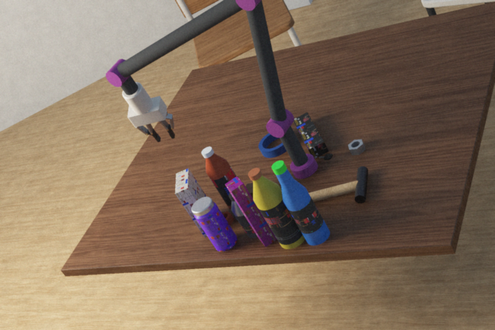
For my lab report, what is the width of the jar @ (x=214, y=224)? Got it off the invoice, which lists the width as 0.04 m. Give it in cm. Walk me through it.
Physical size: about 4.0 cm (as stated)
There's nothing to calculate: the width is 4.0 cm.
